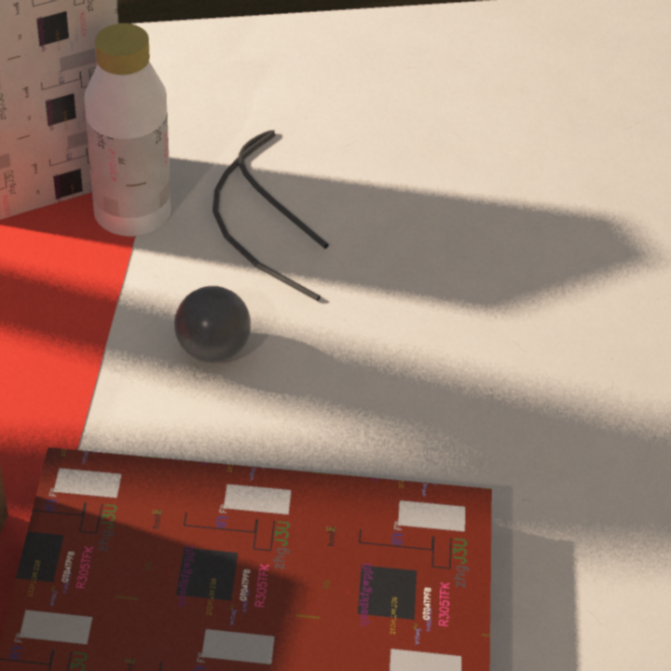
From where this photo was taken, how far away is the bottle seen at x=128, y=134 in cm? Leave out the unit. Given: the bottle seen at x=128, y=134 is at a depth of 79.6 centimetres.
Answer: 79.6
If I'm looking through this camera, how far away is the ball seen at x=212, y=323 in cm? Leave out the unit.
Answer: 75.9
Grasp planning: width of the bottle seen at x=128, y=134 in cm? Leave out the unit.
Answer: 3.9
